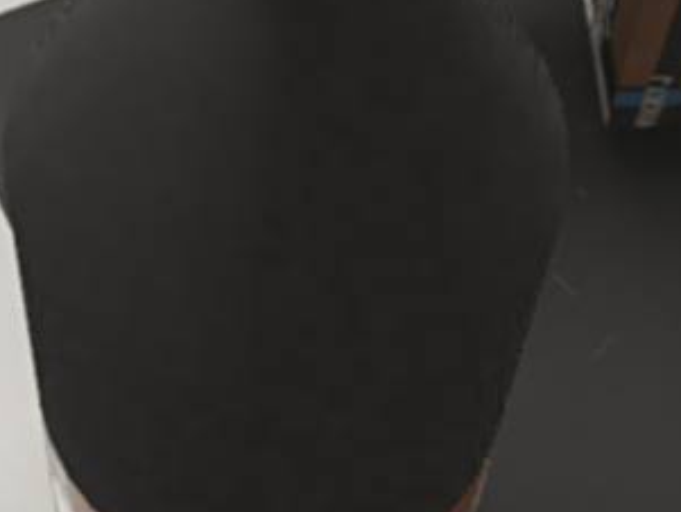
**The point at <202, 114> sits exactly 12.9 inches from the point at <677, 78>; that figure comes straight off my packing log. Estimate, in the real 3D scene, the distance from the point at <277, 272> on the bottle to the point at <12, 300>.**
Approx. 11.4 inches

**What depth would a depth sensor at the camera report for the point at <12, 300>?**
Approx. 22.5 inches

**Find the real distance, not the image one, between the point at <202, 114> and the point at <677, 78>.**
12.9 inches

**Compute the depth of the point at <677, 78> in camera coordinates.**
Approx. 23.1 inches

